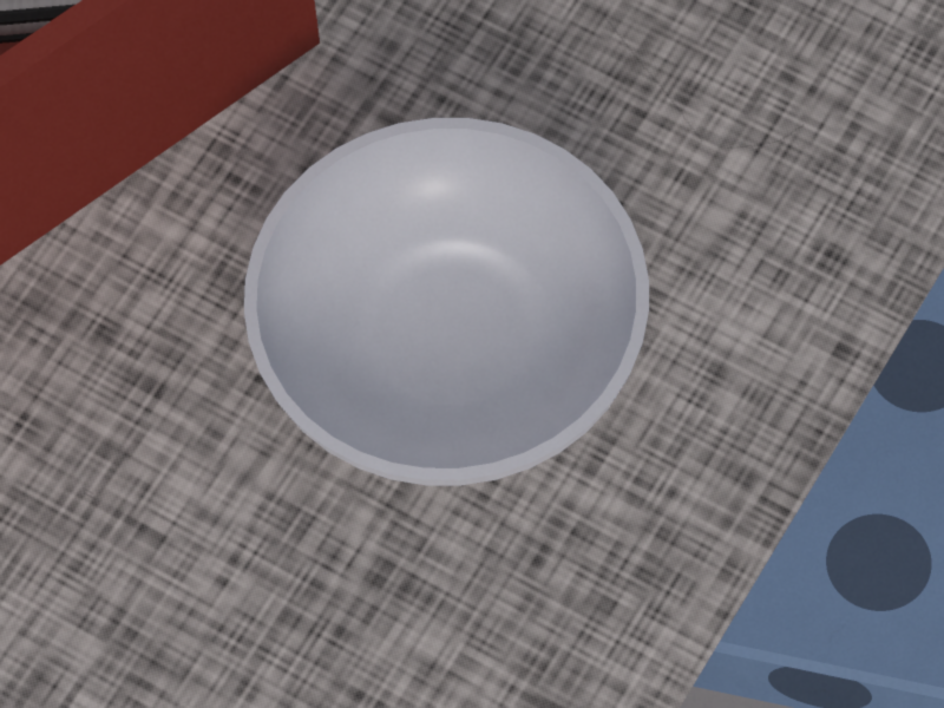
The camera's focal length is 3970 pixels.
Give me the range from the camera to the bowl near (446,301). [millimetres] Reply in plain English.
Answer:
It's roughly 970 mm from the lens.
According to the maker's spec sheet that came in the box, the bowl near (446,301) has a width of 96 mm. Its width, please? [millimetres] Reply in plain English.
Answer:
96 mm wide.
